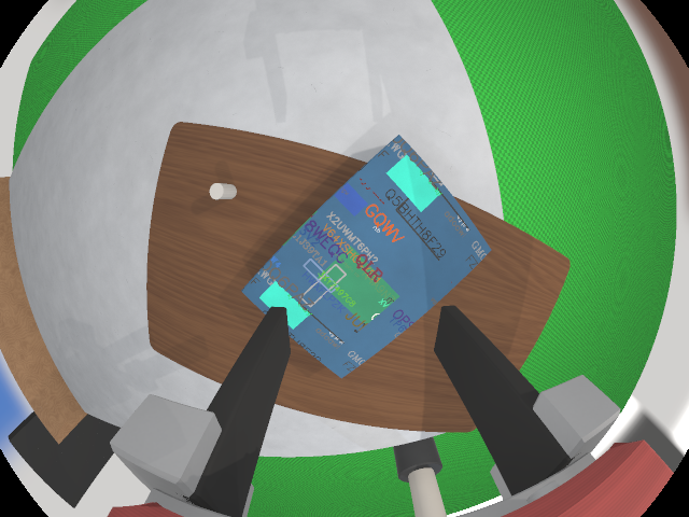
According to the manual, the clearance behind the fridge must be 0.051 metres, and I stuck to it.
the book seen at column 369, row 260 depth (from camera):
0.218 metres.
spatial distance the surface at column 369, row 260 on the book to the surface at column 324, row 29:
0.27 metres.
